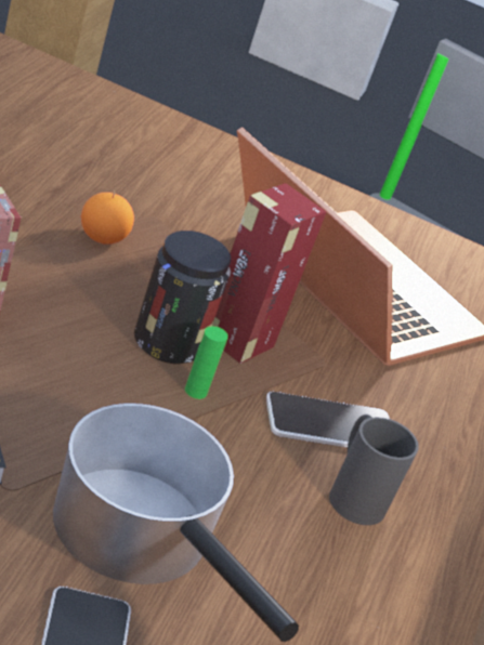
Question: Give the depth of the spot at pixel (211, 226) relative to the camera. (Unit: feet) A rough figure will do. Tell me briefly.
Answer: Seen from the camera, the spot at pixel (211, 226) lies at a depth of 6 feet.

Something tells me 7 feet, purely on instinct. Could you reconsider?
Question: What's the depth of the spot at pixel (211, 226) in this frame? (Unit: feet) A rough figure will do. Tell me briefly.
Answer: In camera coordinates, the spot at pixel (211, 226) has a depth of 6 feet.

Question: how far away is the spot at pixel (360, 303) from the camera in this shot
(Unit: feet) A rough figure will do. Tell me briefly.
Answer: Relative to the camera, the spot at pixel (360, 303) sits at a depth of 6 feet.

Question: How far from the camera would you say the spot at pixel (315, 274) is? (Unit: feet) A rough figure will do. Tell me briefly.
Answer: The spot at pixel (315, 274) sits 6 feet from the camera.

